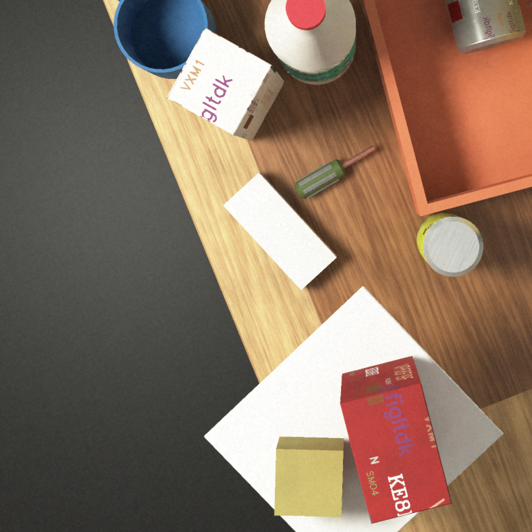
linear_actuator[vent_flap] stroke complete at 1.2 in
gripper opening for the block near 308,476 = 2.1 in
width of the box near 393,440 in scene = 2.4 in
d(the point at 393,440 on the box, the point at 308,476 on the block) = 5.2 in
